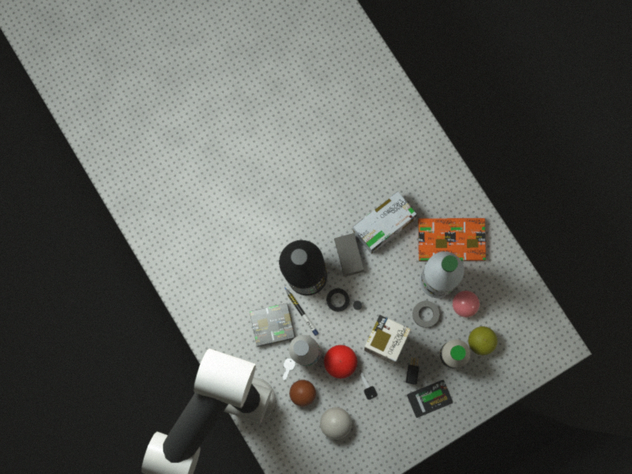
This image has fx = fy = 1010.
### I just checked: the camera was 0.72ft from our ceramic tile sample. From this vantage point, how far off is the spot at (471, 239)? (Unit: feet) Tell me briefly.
7.1ft, roughly.

